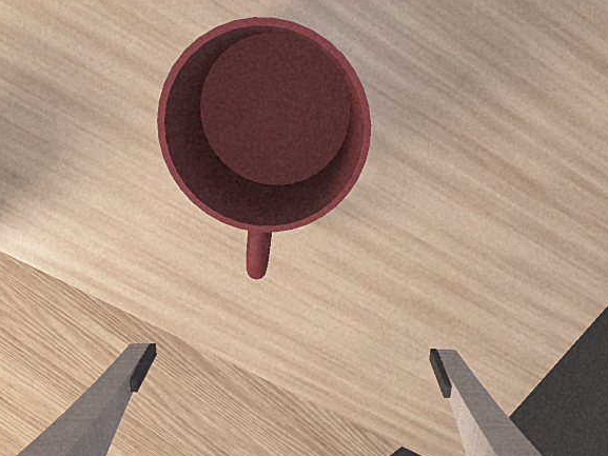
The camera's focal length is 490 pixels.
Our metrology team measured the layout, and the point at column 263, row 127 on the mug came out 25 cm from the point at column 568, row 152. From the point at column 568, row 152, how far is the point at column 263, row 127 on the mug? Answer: 25 cm
